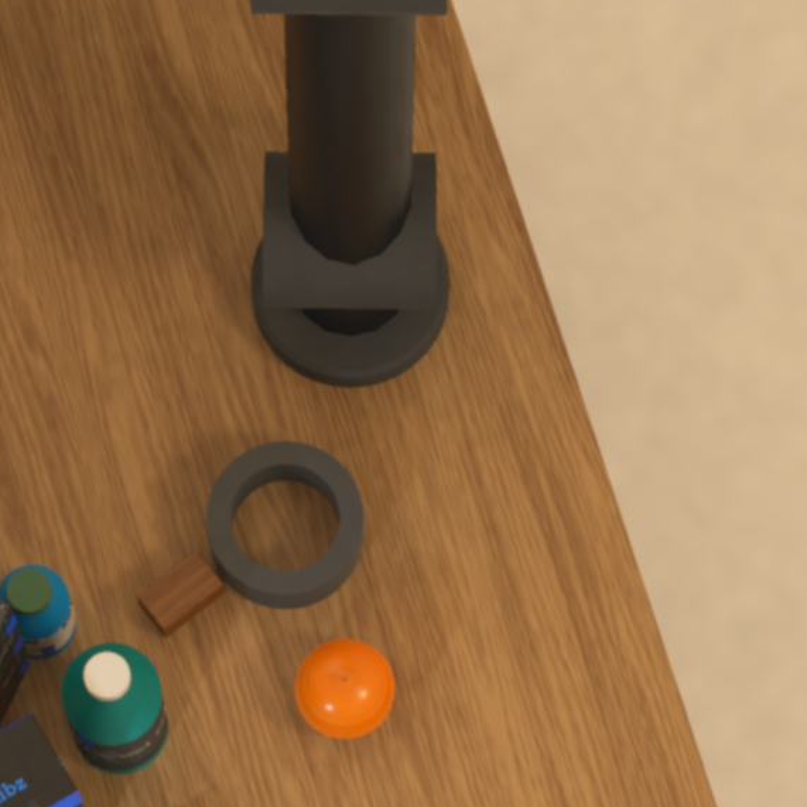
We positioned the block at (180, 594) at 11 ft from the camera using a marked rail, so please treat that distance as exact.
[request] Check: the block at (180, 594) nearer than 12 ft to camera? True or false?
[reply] True.
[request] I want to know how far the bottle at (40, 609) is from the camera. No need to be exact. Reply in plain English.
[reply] 11 ft from the camera.
